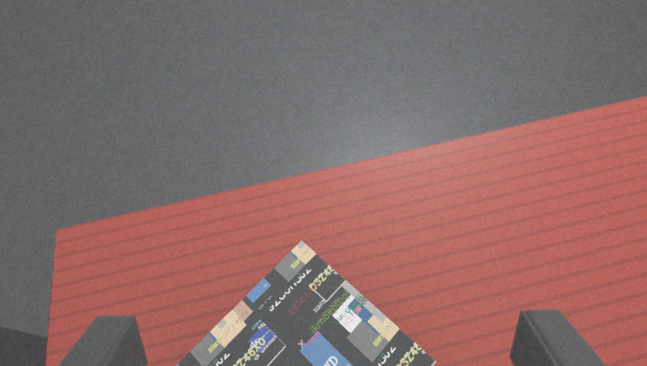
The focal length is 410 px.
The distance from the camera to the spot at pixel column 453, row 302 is 41 cm.
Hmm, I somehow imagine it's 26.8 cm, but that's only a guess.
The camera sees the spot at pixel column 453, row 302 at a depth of 41 cm.
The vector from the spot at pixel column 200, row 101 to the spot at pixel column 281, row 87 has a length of 32.7 cm.
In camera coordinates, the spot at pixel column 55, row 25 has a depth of 188.4 cm.
